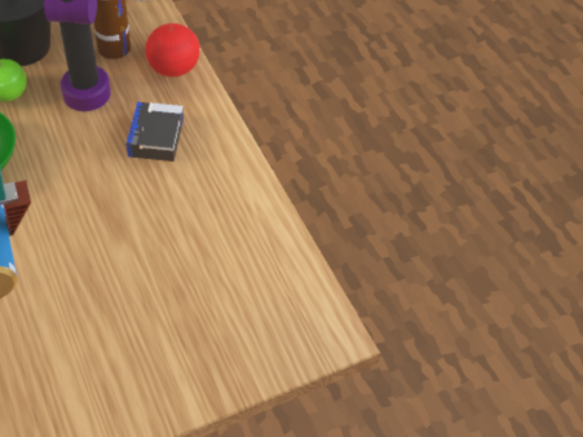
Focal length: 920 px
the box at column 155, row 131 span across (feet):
0.2
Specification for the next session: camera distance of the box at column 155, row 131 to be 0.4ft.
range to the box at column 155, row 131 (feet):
4.3
